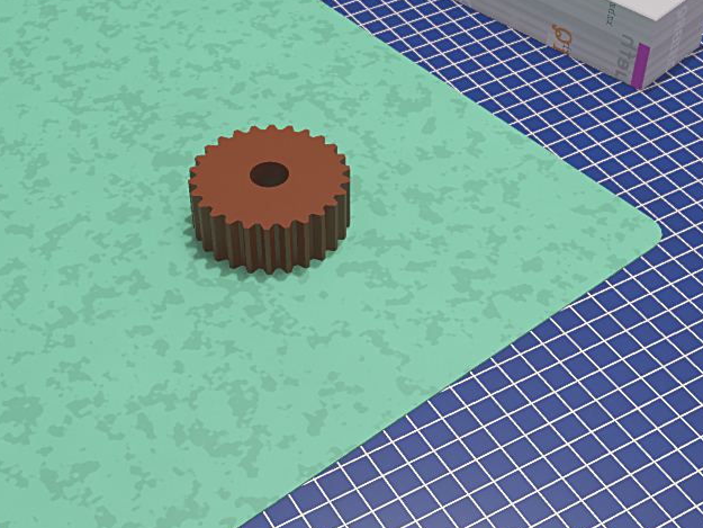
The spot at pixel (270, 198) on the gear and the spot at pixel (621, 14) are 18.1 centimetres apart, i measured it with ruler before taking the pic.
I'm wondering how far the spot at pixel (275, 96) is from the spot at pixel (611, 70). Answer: 14.9 centimetres
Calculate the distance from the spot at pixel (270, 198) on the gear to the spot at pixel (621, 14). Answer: 18.1 centimetres
